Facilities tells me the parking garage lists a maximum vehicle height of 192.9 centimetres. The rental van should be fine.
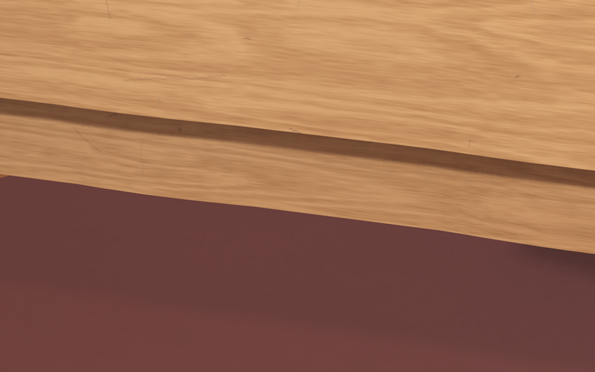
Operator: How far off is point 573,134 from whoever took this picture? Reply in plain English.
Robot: 64.5 centimetres or so.
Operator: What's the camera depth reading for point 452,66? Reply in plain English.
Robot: I'd estimate 65.3 centimetres.
